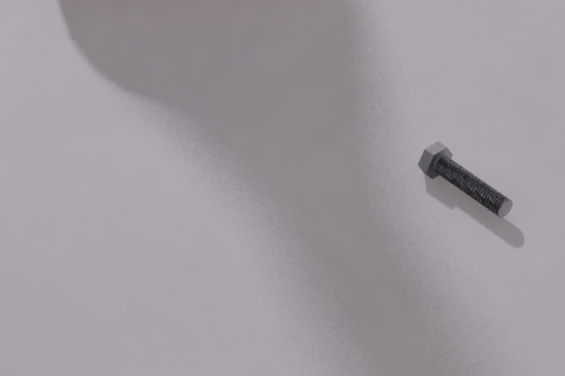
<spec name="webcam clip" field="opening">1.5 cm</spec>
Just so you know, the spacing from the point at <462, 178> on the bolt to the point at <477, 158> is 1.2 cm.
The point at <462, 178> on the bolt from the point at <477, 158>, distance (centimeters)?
1.2

